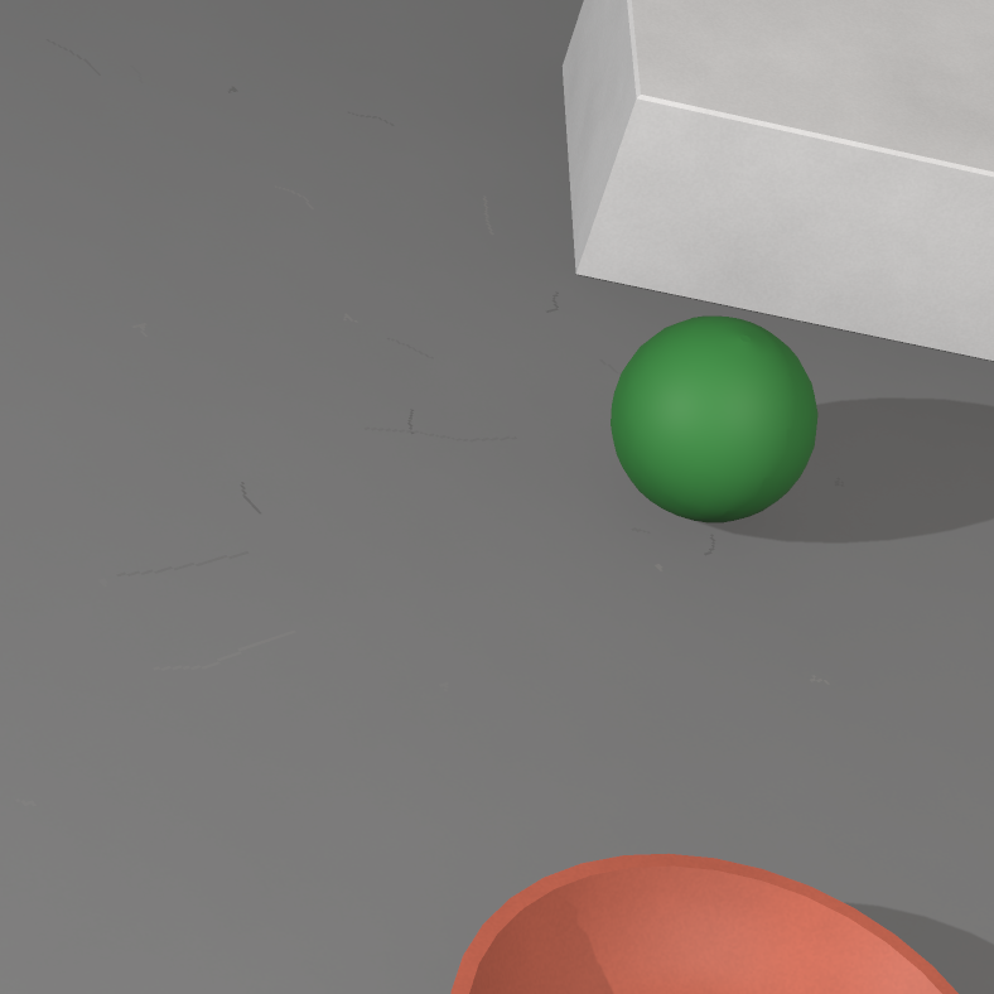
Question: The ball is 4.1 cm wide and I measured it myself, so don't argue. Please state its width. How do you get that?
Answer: Physical size = 4.1 cm (your figure)
So the width is 4.1 cm.
